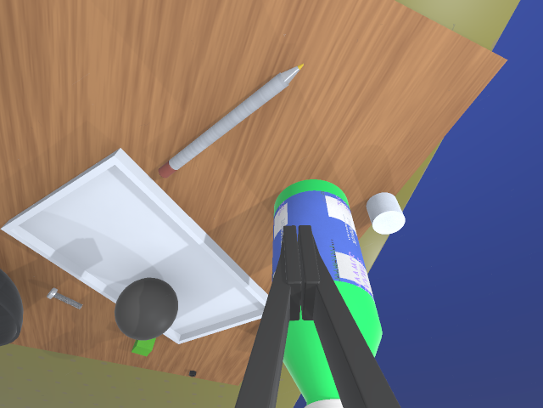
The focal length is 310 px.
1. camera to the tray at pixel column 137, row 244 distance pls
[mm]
296
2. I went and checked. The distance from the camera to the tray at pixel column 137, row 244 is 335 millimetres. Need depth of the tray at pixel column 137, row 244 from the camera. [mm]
335
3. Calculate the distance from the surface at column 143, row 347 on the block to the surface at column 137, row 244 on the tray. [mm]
193
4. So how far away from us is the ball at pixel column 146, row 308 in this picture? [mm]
322
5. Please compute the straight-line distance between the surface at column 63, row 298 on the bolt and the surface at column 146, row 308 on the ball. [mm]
152
